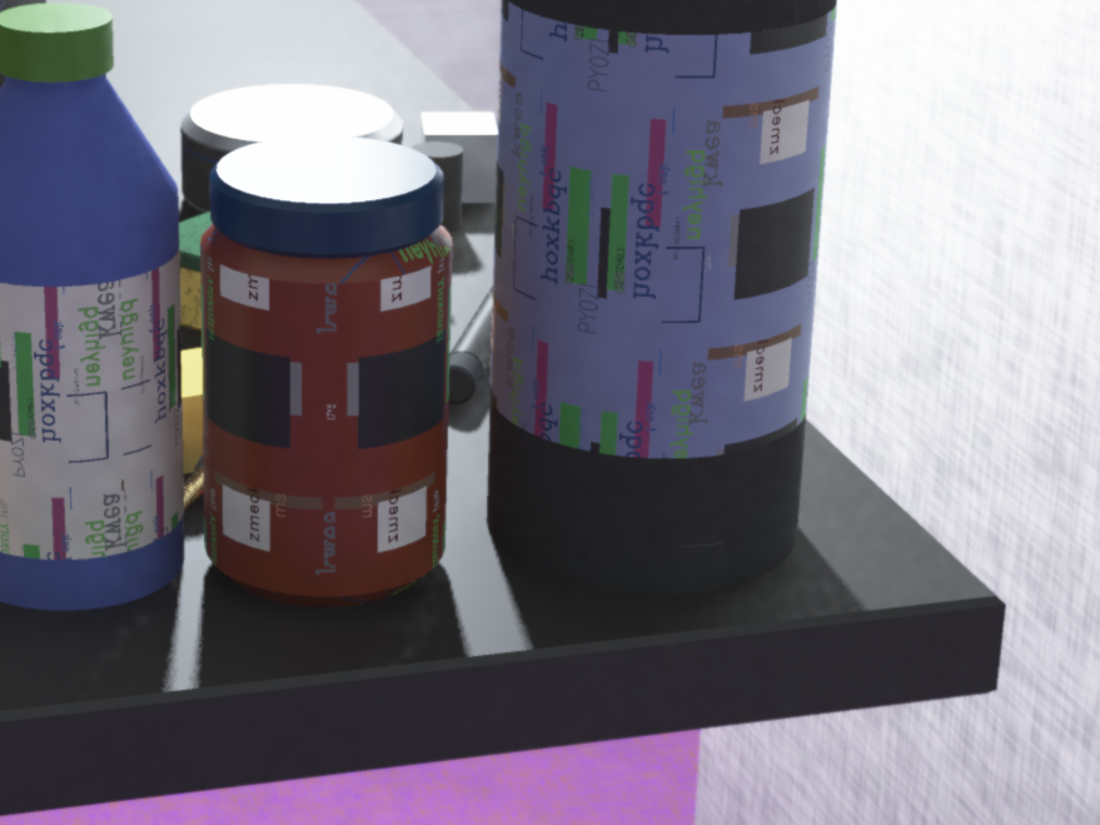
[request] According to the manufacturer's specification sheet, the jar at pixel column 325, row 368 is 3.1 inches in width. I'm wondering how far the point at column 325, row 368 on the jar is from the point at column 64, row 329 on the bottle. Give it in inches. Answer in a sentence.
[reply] I get 3.2 inches.
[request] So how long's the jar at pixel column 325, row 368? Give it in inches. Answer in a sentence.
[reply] It's 6 inches long.
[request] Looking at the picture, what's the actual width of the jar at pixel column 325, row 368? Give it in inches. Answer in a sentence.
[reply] No need to estimate: it's 3.1 inches.
